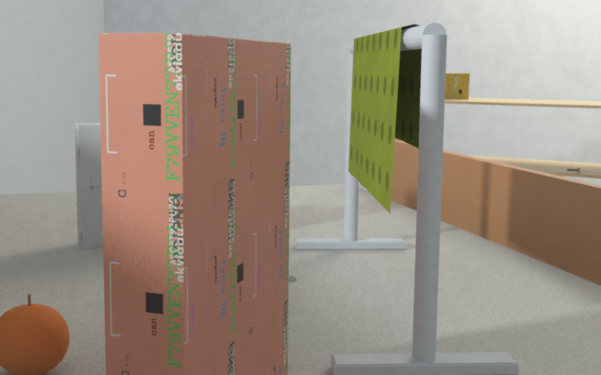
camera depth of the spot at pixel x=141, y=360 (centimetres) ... 53
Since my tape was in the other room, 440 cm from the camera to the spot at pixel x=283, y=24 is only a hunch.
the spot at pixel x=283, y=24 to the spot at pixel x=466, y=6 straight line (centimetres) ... 95.8
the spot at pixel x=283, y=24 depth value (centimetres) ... 432.3
